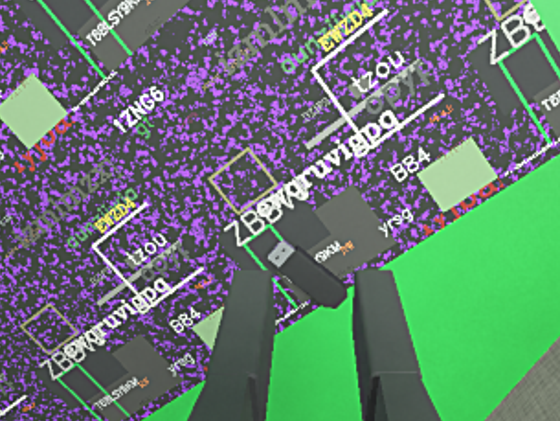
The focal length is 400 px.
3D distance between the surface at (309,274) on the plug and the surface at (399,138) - 9cm.
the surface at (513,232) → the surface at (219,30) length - 18.9cm.
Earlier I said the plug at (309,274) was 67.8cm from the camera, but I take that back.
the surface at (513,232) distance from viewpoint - 21.1cm.
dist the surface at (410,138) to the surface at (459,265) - 7.8cm.
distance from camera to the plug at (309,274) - 22.9cm.
